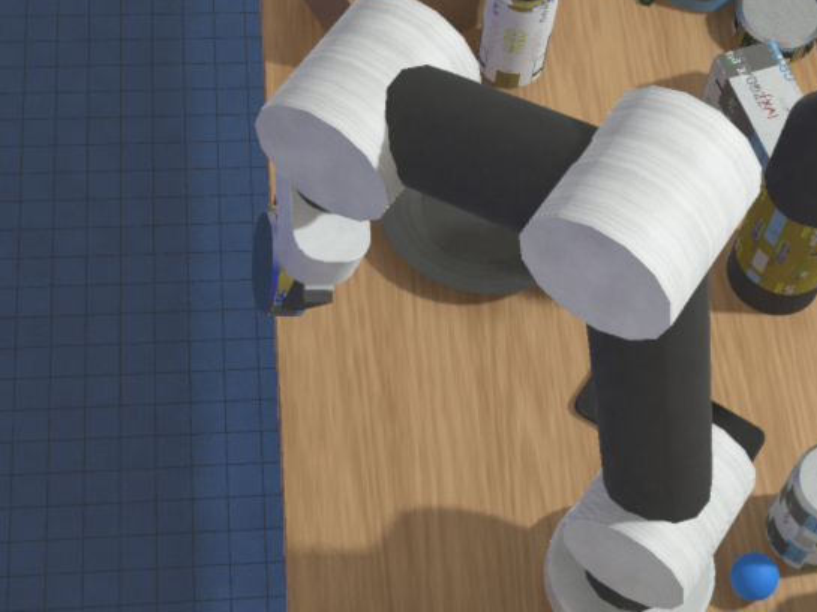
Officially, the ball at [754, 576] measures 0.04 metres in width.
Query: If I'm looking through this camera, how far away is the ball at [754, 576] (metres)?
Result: 1.59 metres.
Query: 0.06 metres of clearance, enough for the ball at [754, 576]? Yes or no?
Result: Yes.
